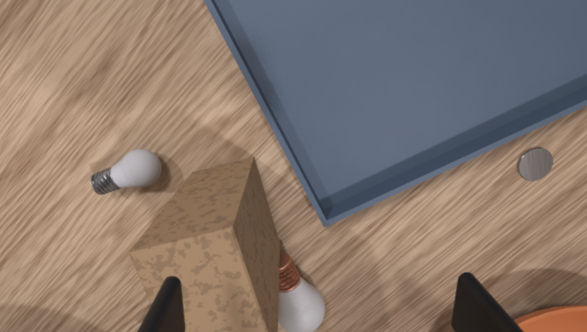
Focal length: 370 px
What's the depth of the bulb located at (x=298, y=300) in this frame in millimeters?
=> 223
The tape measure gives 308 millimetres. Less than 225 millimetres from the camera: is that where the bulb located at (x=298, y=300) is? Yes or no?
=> No
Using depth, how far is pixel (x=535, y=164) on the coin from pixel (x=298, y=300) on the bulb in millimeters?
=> 234
